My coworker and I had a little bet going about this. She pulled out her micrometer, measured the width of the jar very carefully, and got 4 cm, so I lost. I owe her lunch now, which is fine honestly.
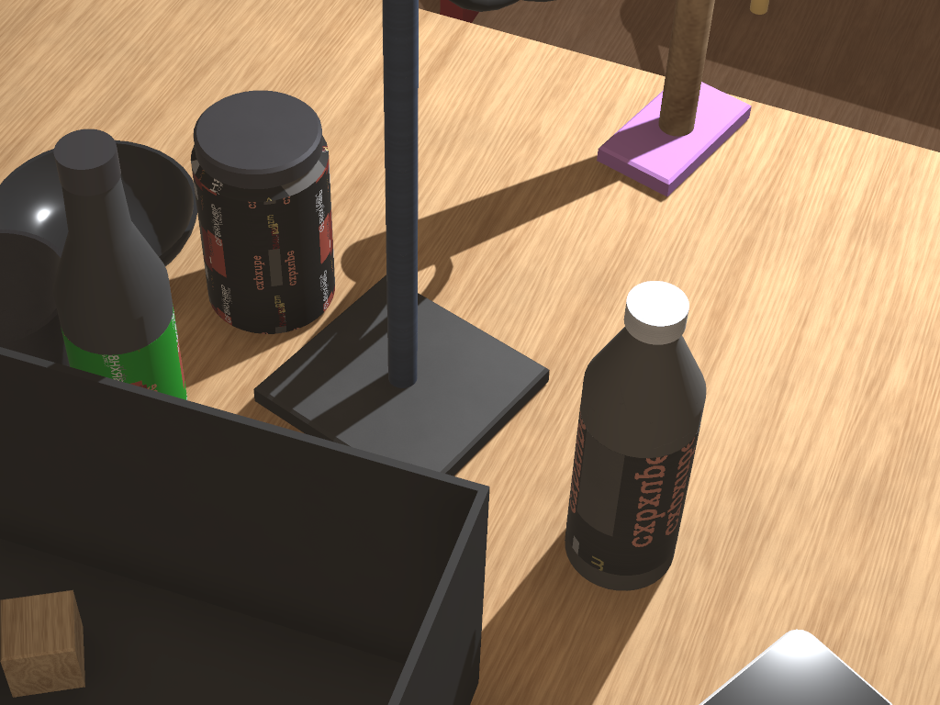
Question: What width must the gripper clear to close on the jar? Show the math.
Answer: Physical span = 4.0 cm, as given
So the width is 4.0 cm.
